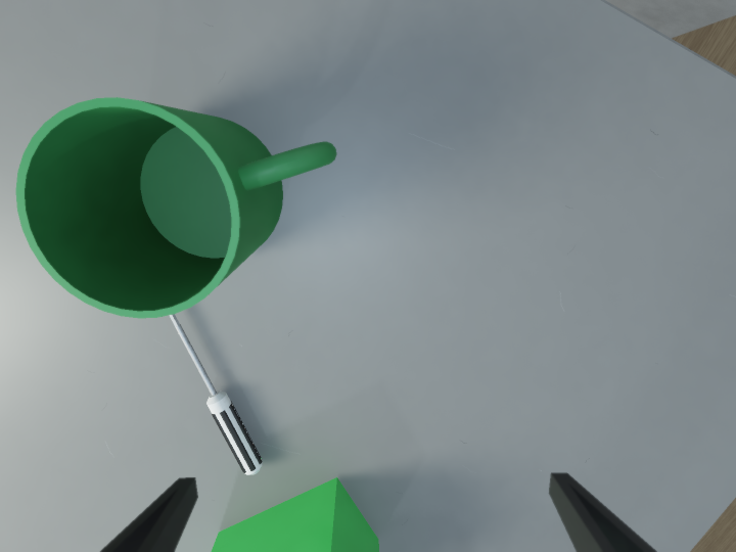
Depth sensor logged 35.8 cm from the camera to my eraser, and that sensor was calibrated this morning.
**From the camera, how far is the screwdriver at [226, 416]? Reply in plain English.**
It's roughly 27.6 cm from the lens.

